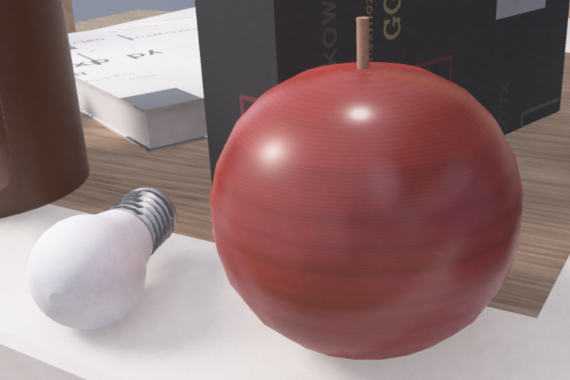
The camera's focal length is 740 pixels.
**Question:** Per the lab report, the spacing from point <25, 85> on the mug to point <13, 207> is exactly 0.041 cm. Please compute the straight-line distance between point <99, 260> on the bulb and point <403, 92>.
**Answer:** Somewhere around 0.078 meters.

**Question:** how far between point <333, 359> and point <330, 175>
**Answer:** They're about 0.052 meters apart.

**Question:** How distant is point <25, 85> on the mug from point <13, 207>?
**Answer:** That 0.041 cm doesn't fit this picture. I'd estimate 0.041 meters.

